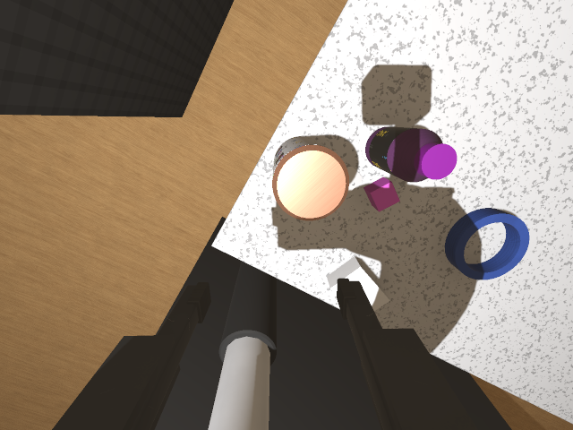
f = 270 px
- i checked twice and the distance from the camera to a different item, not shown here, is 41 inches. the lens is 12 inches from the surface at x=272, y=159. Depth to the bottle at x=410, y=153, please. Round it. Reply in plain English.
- 9 inches from the camera.
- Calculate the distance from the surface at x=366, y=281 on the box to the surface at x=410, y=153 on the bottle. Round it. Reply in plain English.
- Straight line: 7 inches.
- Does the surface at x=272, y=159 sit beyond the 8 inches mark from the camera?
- Yes.
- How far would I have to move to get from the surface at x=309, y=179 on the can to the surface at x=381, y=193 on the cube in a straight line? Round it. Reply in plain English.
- I get 5 inches.
